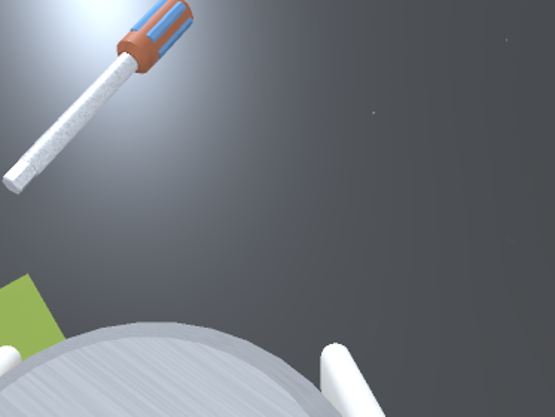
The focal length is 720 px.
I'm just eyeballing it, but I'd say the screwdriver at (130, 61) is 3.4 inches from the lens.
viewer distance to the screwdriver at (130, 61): 11.5 inches
